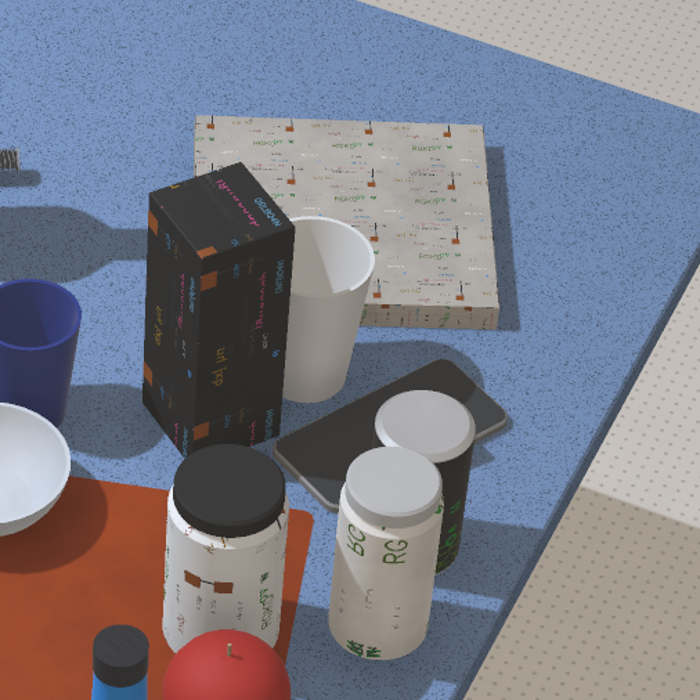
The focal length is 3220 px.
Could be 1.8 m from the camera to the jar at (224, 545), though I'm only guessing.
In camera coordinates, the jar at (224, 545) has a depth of 2 m.
